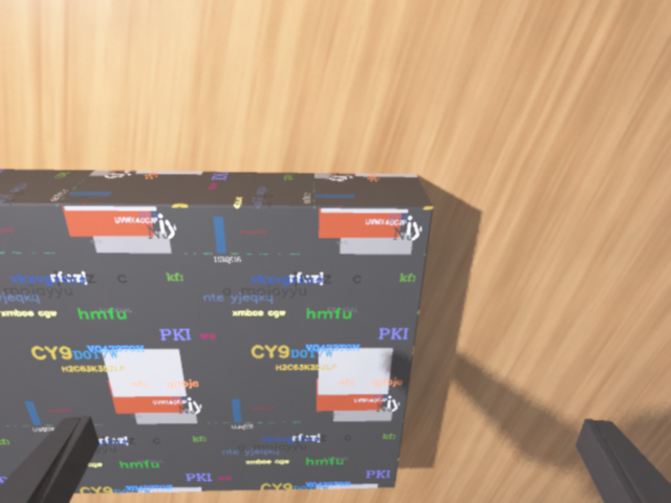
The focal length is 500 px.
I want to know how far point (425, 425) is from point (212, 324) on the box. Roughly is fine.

About 17 centimetres.

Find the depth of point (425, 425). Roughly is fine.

About 32 centimetres.

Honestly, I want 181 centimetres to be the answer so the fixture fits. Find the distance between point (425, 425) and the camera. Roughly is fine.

About 32 centimetres.

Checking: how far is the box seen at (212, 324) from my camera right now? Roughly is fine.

About 22 centimetres.

